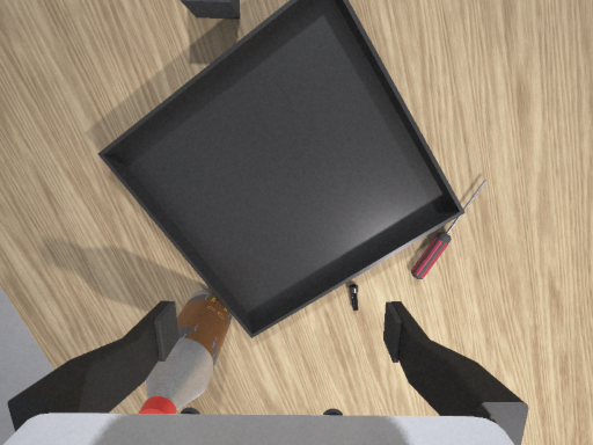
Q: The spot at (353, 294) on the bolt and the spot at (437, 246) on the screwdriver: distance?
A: 12.1 cm.
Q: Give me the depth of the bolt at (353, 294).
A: 41.5 cm.
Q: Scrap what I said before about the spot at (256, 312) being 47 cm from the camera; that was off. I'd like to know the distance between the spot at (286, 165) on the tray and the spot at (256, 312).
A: 20.4 cm.
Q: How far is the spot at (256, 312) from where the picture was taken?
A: 43.2 cm.
